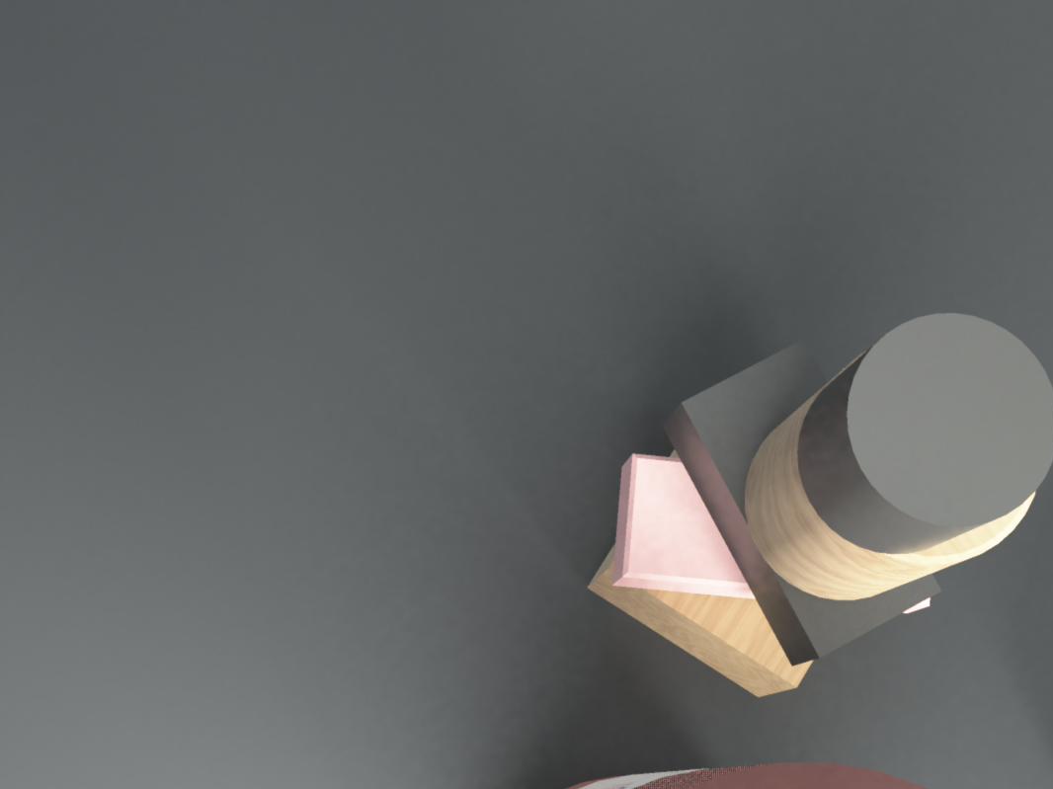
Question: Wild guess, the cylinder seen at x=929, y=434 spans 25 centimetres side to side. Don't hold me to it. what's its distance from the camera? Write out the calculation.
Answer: True size ≈ 3.4 cm
Edge pixels: (883, 336), (968, 530)
Apparent size = √((968 - 883)² + (530 - 336)²) = 212 px
Focal length ≈ 2290 px
Depth = focal length × true size / apparent size = 2290 × 3.4 / 212 = 36.7 cm
